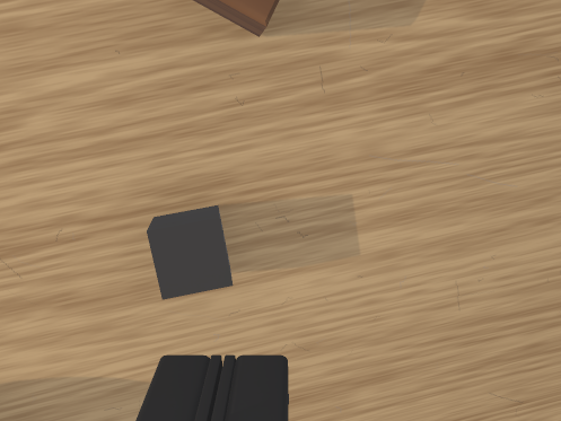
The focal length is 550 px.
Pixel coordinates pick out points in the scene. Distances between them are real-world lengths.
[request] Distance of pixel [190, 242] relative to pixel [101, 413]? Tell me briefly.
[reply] Close to 80 millimetres.
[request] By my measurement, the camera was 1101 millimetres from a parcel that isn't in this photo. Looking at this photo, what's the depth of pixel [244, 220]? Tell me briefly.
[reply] About 190 millimetres from the camera.
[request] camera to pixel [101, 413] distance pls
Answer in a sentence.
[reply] That's 196 millimetres.
